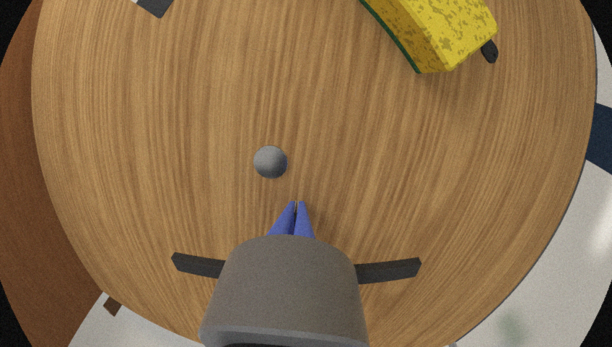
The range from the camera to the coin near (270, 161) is 13.5 centimeters.
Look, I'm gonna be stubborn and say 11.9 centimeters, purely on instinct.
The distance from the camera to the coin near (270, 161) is 13.5 centimeters.
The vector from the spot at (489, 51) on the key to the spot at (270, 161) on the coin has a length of 19.5 centimeters.
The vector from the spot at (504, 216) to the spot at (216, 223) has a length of 31.7 centimeters.
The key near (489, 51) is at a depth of 9 centimeters.
